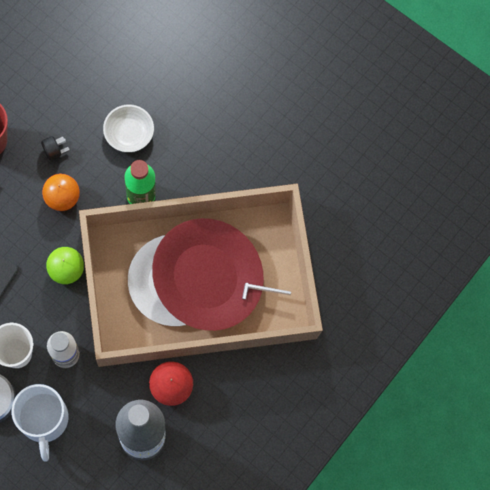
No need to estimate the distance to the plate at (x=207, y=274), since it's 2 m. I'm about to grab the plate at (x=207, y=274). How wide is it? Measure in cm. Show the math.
Distance ≈ 200.0 cm (given)
Edge pixels: (152, 274), (263, 274)
Span in the image = 263 − 152 = 111 px
Focal length ≈ 1140 px
Physical span = distance × span in the image / focal length = 200.0 × 111 / 1140 = 19.5 cm
